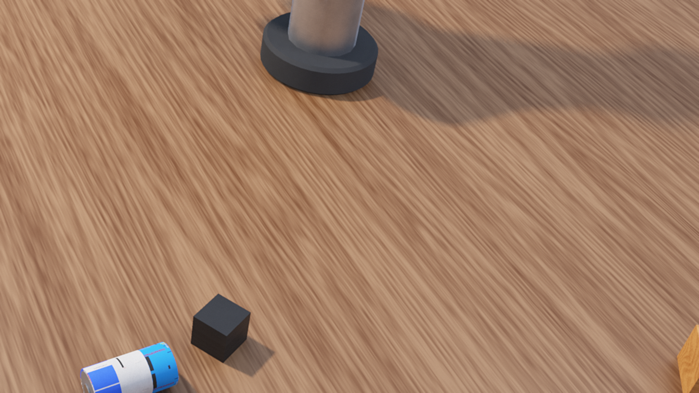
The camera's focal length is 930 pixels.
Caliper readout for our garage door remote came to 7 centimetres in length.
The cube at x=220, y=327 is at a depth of 70 centimetres.
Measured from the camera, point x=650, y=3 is 136 centimetres away.
